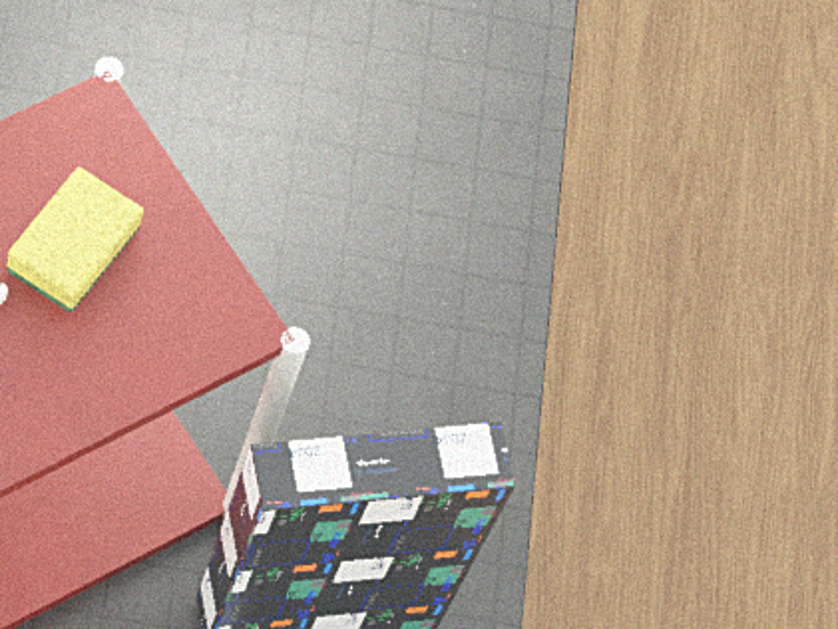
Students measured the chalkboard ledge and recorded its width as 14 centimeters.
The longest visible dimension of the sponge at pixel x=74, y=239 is 9 centimeters.
